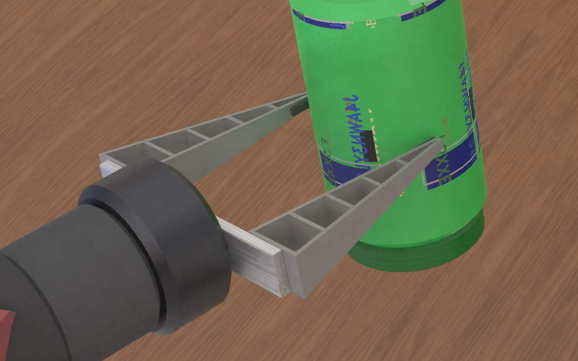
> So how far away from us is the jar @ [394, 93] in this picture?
792 mm or so.
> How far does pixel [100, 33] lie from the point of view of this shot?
2432 mm.
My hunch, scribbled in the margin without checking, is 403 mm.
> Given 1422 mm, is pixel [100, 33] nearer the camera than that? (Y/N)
N
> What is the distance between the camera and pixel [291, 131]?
2283 mm.
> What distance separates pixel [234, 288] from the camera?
Approximately 2075 mm.
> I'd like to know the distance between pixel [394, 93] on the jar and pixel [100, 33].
I get 1678 mm.
